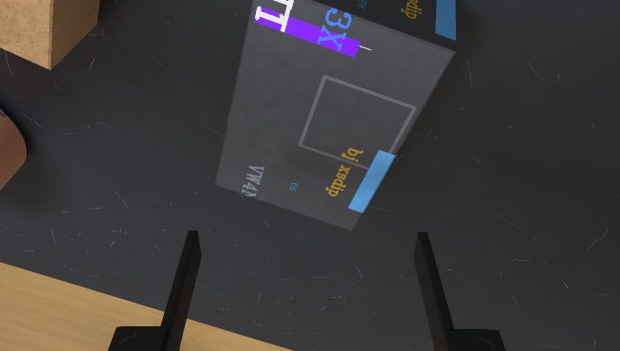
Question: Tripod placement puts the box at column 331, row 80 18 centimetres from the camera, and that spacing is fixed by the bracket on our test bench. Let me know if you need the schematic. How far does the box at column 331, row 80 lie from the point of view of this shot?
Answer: 18 centimetres

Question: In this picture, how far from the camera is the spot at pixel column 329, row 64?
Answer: 17.5 centimetres

